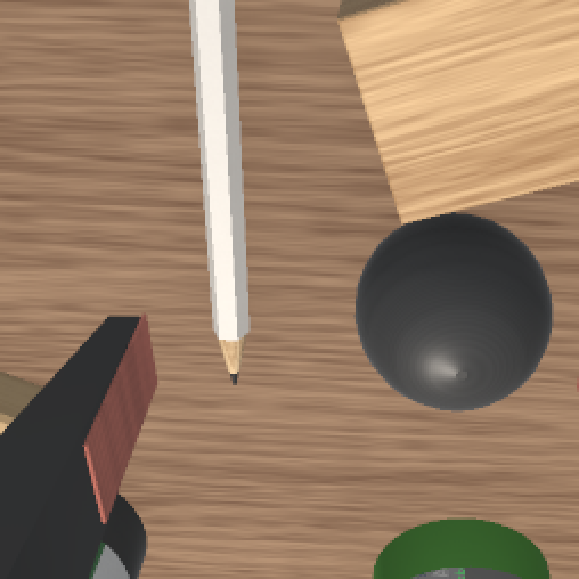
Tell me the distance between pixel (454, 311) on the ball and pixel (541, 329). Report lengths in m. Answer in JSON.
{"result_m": 0.019}
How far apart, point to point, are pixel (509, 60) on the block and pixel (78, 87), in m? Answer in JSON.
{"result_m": 0.093}
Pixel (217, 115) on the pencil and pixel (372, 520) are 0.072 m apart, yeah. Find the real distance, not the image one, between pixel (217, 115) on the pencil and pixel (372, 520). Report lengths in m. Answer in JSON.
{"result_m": 0.072}
